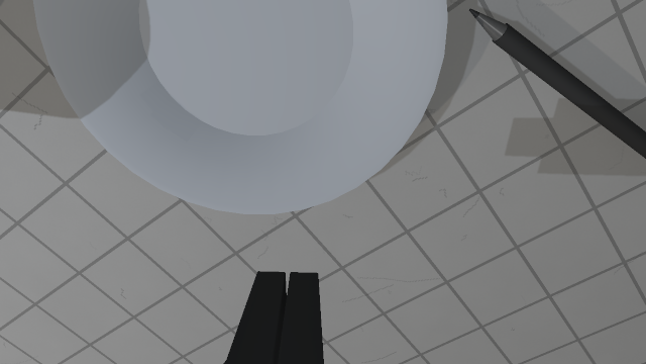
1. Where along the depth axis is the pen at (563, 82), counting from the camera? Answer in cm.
17 cm.
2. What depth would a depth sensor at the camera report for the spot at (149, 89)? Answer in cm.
17.9 cm.
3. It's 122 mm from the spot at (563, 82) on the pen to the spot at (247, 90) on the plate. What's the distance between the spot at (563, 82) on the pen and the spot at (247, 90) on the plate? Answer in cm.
12.2 cm.
